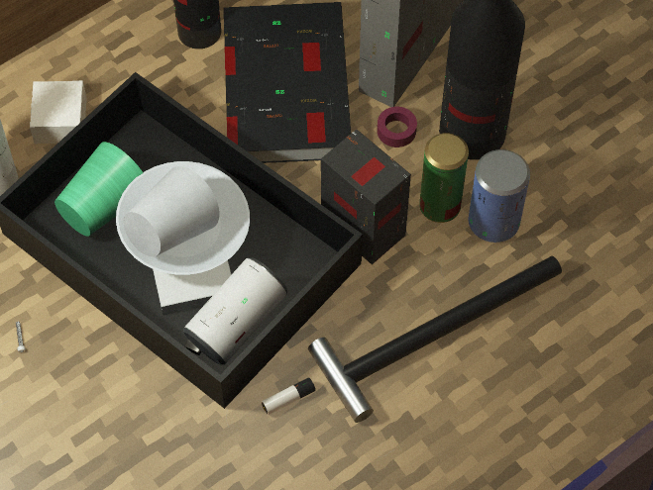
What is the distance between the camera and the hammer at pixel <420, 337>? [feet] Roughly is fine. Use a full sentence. The hammer at pixel <420, 337> is at a depth of 6 ft.
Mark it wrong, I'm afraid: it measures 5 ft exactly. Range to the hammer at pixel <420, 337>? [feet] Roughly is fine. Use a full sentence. Seen from the camera, the hammer at pixel <420, 337> lies at a depth of 5 ft.
